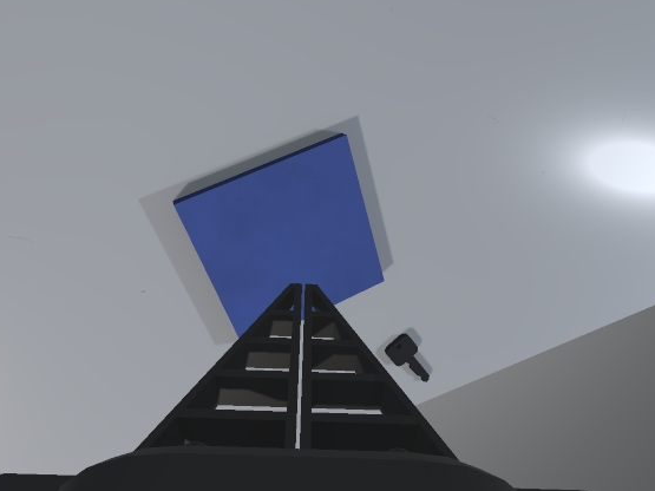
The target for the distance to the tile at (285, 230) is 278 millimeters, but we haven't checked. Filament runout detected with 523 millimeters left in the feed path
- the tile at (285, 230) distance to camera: 221 millimeters
